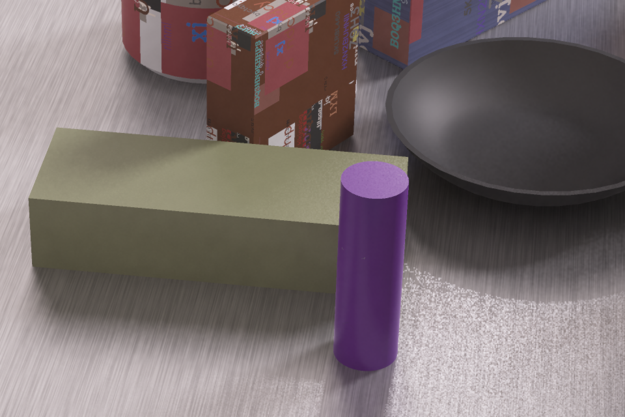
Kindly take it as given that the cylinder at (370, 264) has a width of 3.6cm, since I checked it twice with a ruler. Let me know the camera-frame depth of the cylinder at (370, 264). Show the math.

Actual span ≈ 3.6 cm (given)
Edges: (337, 264), (402, 267)
Apparent span = √((402 − 337)² + (267 − 264)²) = 65 px
Focal length ≈ 2110 px
Depth = focal length × actual span ÷ apparent span = 2110 × 3.6 ÷ 65 = 116.9 cm
